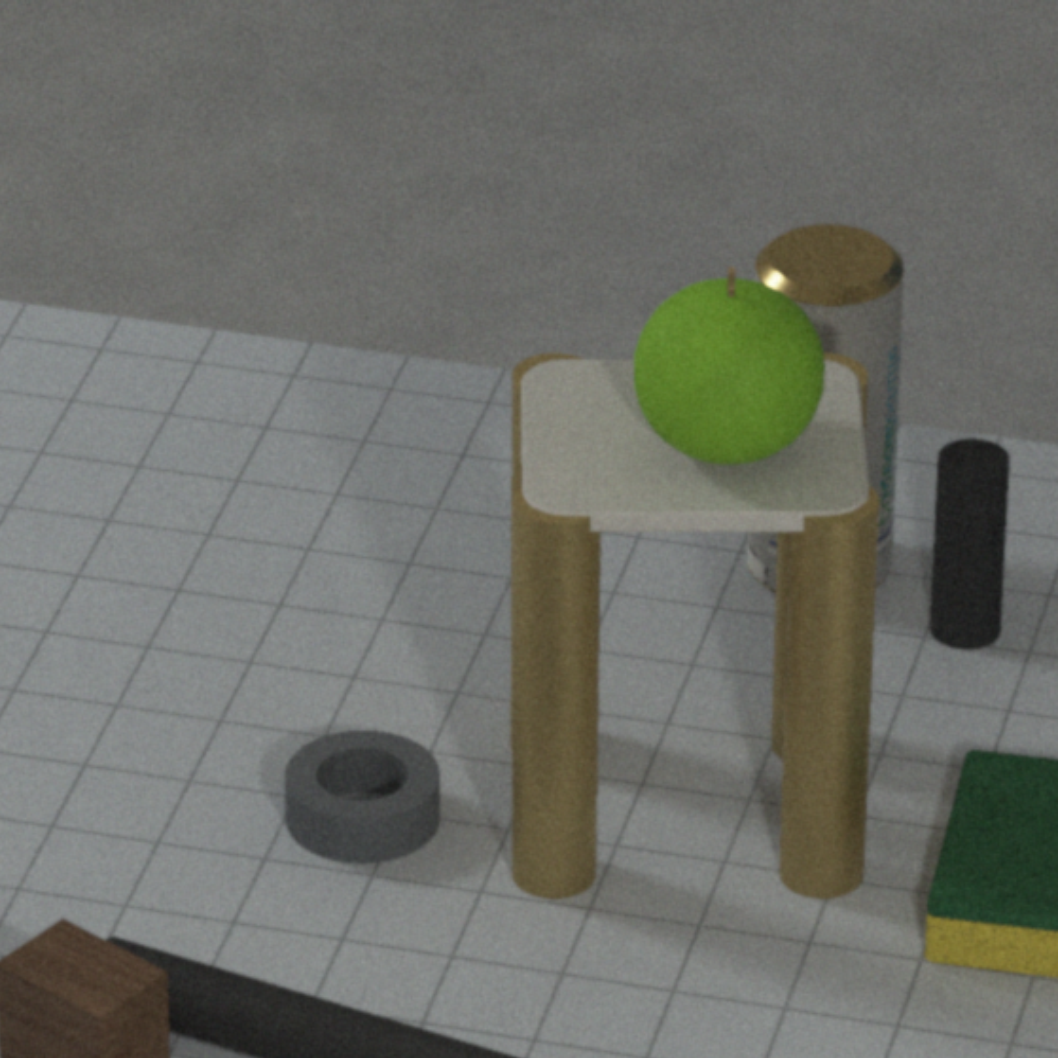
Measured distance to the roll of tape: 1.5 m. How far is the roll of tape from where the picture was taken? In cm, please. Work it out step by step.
Depth ≈ 150.0 cm (as stated)
Answer: 150.0 cm
